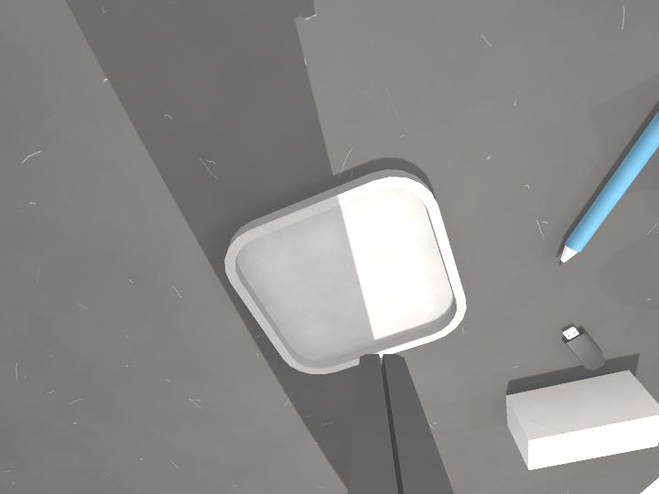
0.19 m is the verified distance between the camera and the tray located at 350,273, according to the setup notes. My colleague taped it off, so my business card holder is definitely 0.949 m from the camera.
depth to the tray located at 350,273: 0.19 m.
